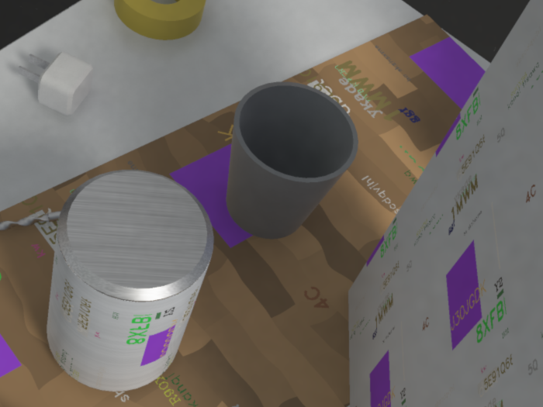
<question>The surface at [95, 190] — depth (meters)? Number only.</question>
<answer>0.45</answer>
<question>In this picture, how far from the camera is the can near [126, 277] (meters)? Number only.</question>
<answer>0.42</answer>
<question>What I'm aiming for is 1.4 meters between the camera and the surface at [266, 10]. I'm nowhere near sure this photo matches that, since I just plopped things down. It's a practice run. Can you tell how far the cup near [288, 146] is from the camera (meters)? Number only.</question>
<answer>0.6</answer>
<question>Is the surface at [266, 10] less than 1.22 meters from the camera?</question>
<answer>yes</answer>
